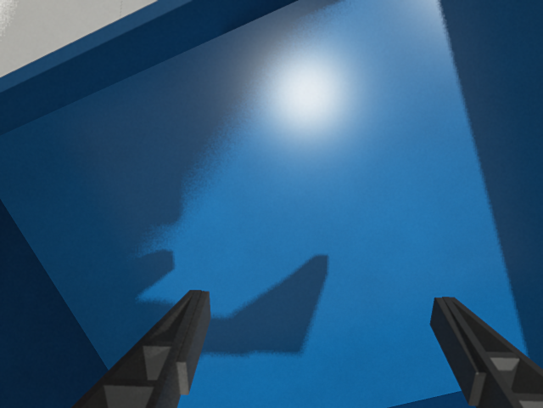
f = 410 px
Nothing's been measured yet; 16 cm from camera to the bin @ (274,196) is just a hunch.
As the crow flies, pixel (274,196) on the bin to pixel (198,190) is 4 cm.
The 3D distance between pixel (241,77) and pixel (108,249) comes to 11 cm.
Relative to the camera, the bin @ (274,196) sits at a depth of 20 cm.
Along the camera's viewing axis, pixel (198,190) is 20 cm out.
